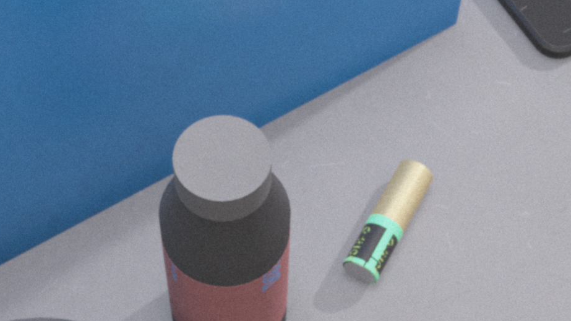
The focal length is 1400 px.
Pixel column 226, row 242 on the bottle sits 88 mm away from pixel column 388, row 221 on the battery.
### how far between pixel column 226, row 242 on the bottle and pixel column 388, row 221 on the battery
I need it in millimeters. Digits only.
88

